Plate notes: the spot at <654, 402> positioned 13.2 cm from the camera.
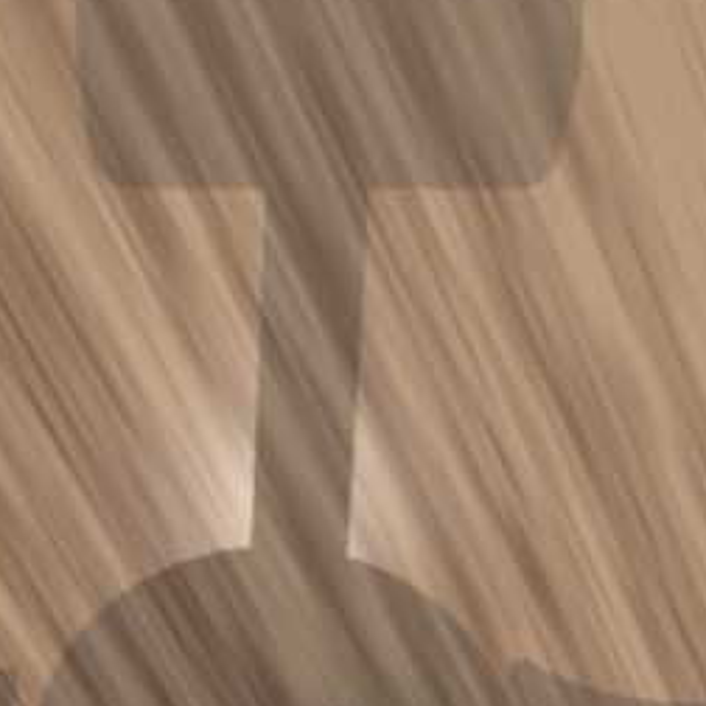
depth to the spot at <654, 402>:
13.2 cm.
